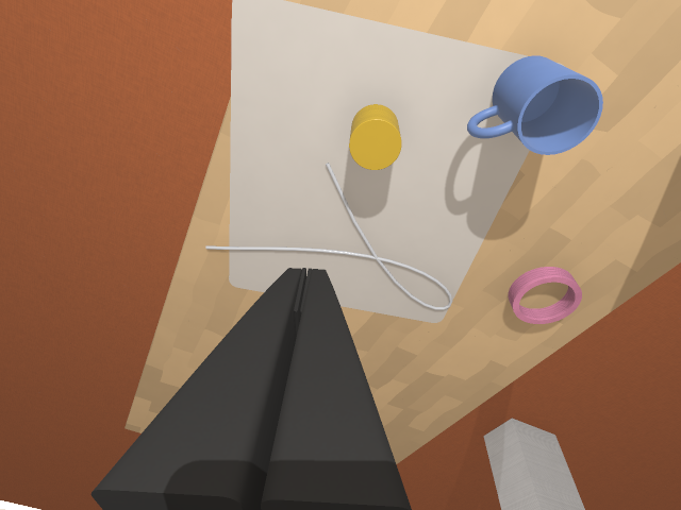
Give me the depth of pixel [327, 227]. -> Around 52.6 cm.
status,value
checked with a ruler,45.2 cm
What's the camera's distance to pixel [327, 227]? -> 45.2 cm.
